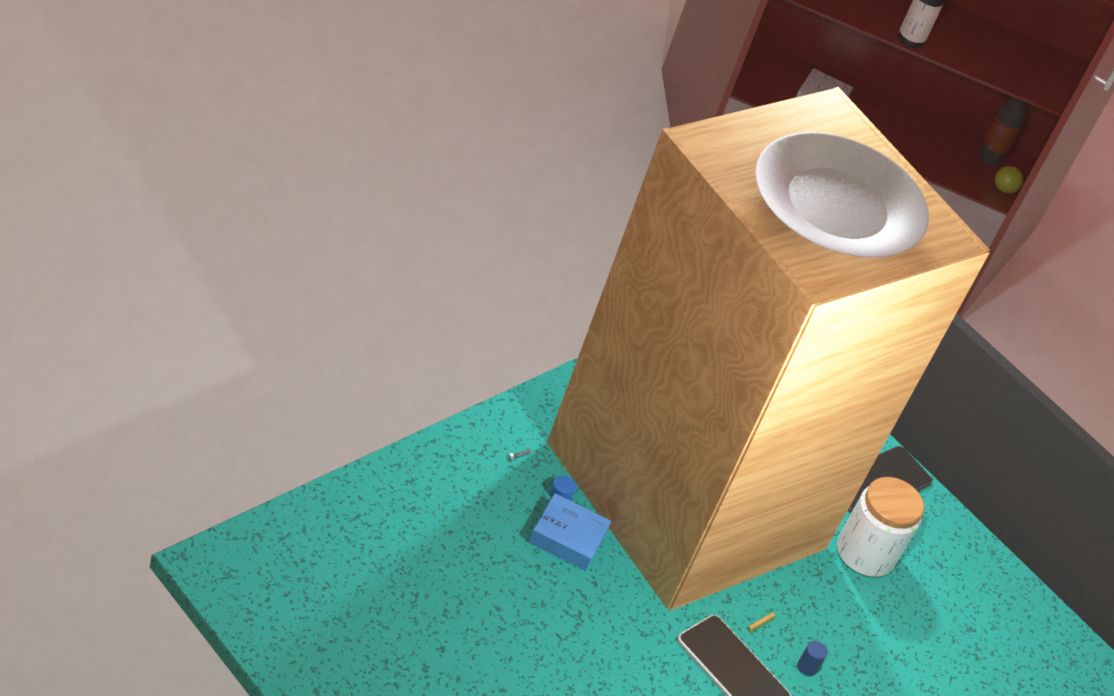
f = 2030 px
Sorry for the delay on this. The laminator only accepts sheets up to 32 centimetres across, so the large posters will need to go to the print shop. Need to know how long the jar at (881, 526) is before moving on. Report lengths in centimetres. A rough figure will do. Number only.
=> 14
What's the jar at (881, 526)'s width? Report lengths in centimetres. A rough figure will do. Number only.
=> 8
